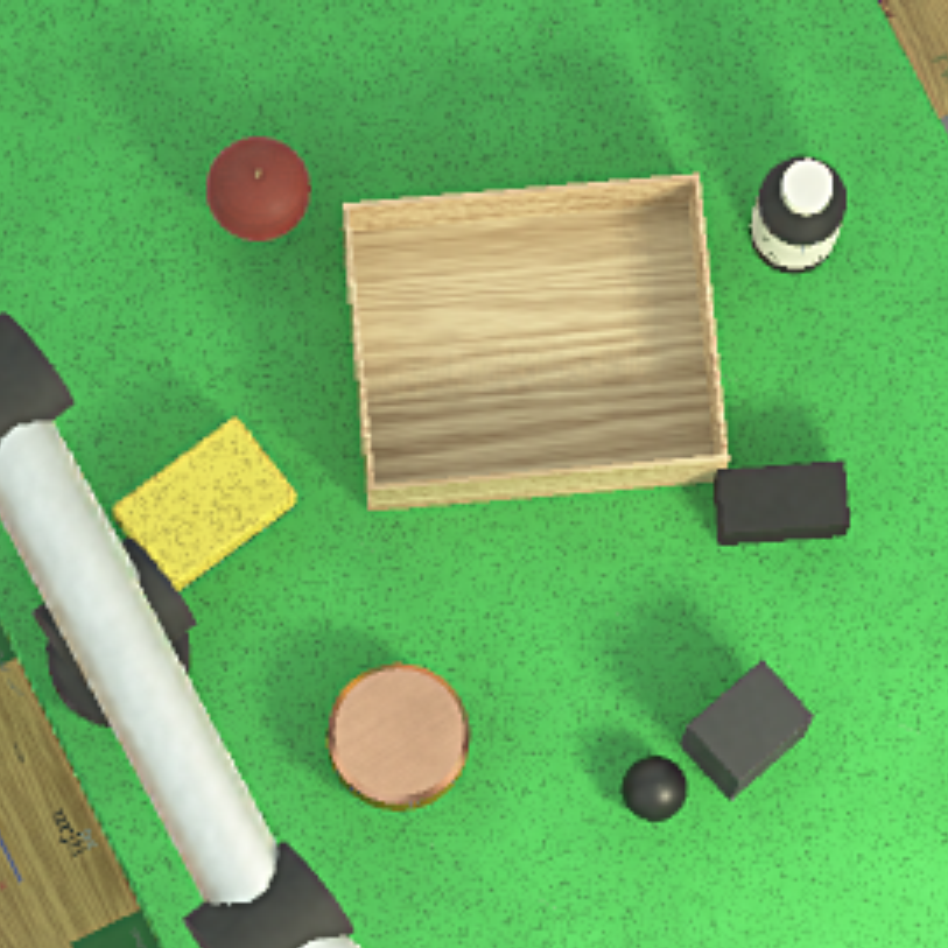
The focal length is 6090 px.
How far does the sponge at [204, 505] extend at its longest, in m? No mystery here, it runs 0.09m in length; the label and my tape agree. 0.09m end to end.
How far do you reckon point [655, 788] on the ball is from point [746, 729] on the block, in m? 0.07m
